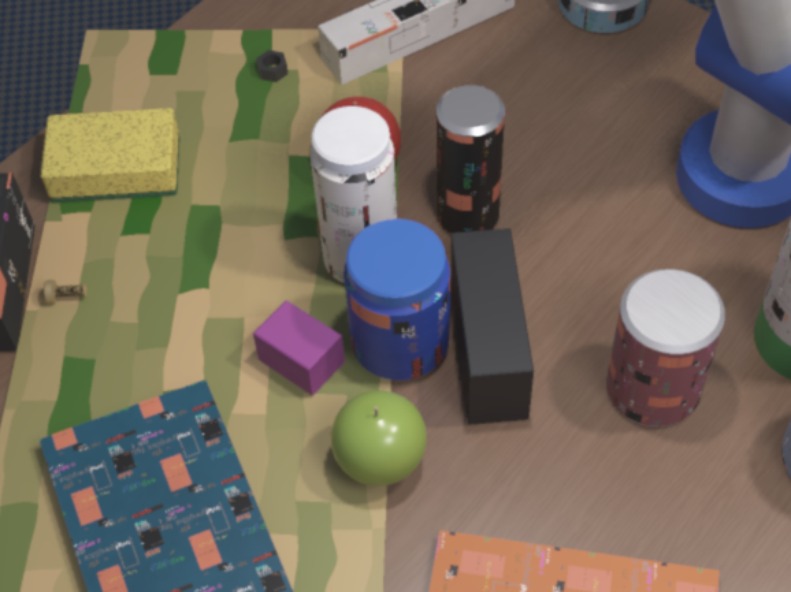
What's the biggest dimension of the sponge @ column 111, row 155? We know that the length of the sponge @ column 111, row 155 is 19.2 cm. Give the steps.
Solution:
Real size ≈ 19.2 cm (your figure)
So the length is 19.2 cm.
